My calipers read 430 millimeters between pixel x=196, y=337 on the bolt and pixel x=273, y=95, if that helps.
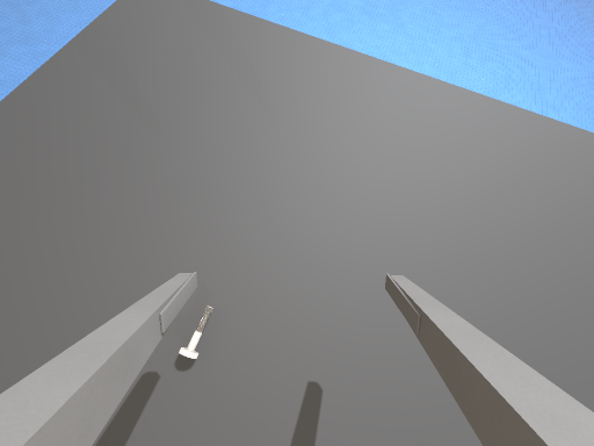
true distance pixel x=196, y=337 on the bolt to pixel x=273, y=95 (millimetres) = 430
